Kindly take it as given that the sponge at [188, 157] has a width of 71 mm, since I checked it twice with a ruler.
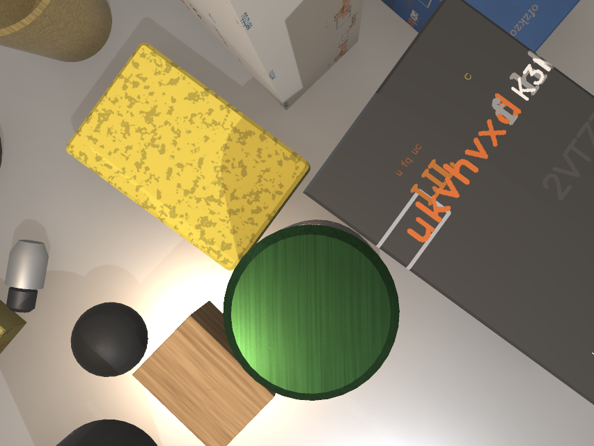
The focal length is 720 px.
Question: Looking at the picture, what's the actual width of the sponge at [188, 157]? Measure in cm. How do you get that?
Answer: True size = 7.1 cm (as stated)
No estimate is needed, so the answer is 7.1 cm.
